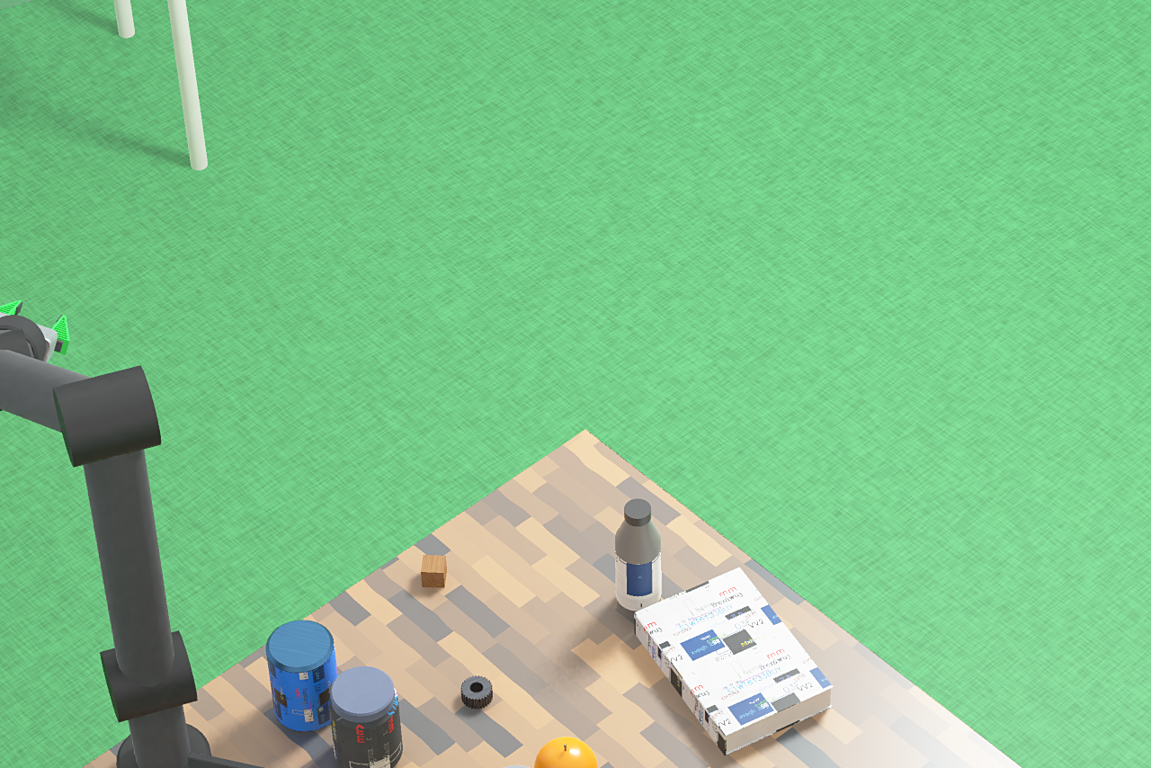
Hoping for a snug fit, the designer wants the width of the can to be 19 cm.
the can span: 12 cm
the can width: 7 cm
